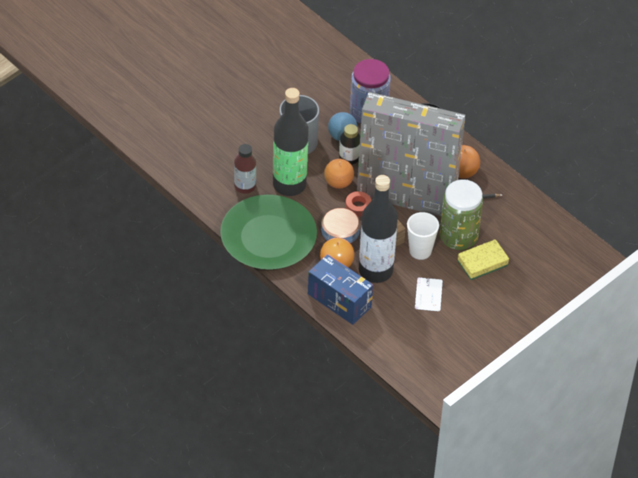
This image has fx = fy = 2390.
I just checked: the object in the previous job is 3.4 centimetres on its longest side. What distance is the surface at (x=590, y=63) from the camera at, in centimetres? 679 centimetres
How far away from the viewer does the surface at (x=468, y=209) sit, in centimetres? 517 centimetres
